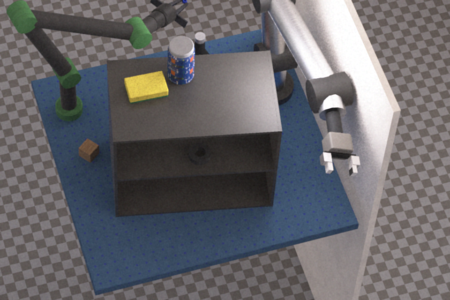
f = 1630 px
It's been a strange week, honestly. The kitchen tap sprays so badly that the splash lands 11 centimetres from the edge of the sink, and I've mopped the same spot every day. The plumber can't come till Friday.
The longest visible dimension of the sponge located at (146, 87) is 11 centimetres.
